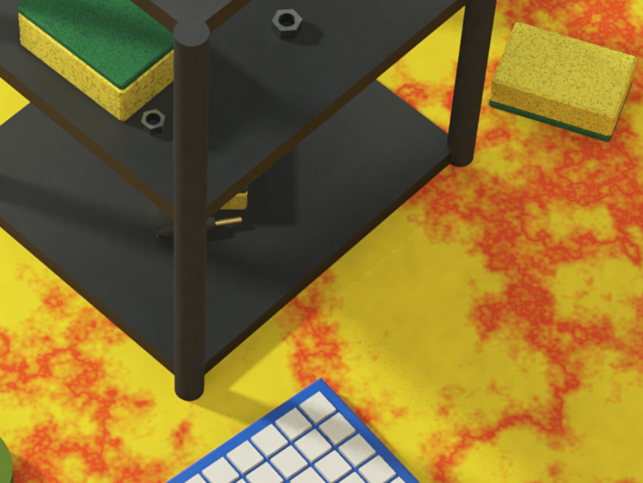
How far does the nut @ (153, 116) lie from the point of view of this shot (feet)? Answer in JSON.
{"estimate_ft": 5.2}
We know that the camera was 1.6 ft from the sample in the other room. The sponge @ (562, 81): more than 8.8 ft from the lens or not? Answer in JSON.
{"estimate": false}
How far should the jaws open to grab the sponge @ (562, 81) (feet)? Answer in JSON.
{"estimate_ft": 0.2}
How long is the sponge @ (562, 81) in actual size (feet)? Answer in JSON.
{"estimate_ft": 0.3}
